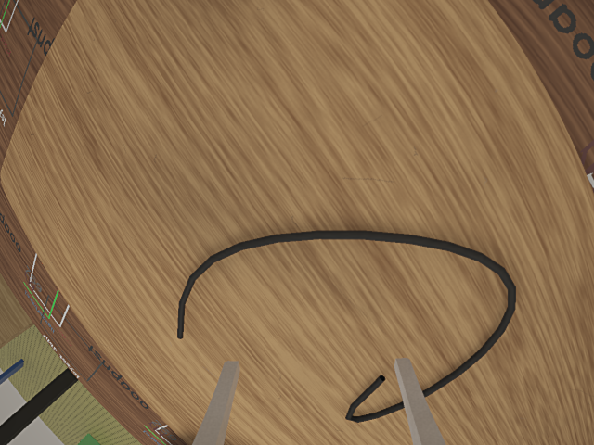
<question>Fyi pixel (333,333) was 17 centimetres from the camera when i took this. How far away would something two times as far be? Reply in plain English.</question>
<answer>That comes to 34 centimetres.</answer>
